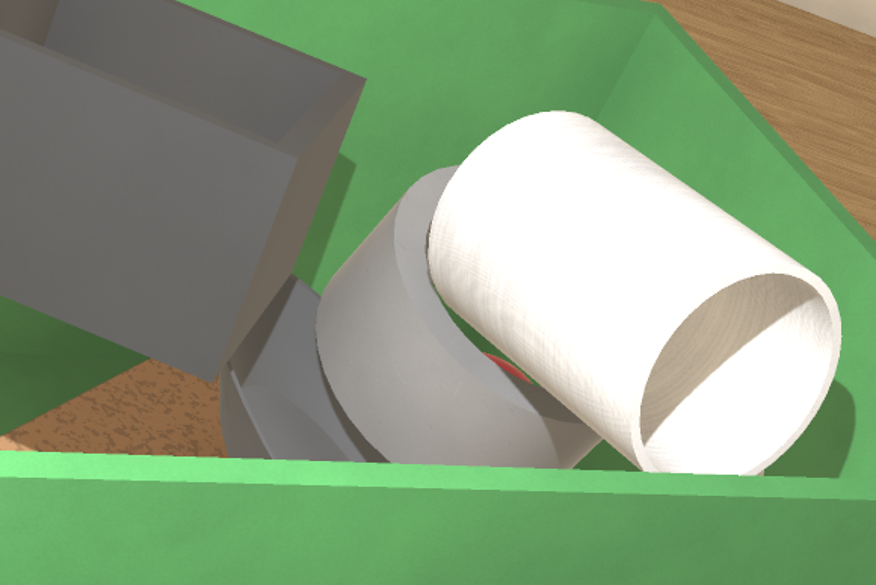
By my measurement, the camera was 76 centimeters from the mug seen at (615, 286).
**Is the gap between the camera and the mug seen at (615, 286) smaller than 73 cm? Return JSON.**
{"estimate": false}

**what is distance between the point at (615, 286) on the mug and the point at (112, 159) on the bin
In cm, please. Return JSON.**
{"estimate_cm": 15.5}

